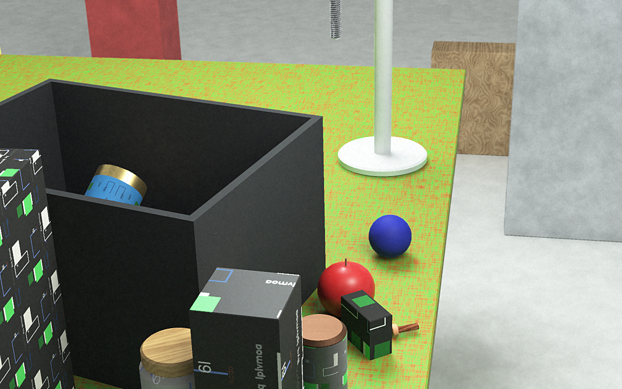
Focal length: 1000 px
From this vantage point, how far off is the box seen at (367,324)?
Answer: roughly 109 centimetres
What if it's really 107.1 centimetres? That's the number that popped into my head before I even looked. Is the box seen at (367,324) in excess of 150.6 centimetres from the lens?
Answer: no
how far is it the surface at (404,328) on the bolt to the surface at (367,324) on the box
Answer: roughly 7.2 centimetres
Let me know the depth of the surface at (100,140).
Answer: roughly 132.7 centimetres
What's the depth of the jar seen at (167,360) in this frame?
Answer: roughly 85.7 centimetres
